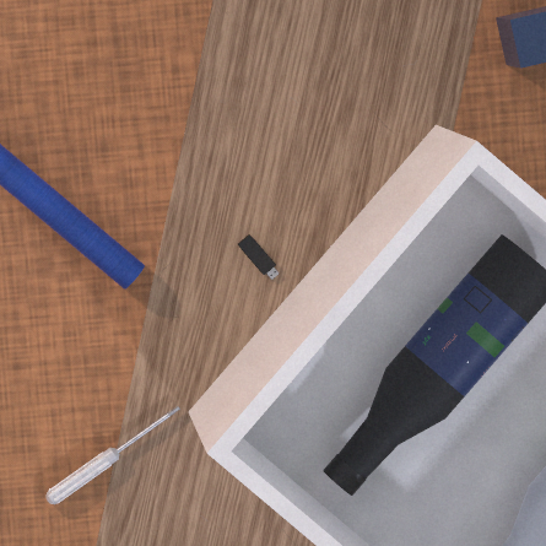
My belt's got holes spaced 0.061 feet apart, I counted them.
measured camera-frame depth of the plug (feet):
6.8
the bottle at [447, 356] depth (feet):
6.6
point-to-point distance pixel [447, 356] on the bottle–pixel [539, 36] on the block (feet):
0.8
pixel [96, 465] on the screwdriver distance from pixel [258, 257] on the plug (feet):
0.7
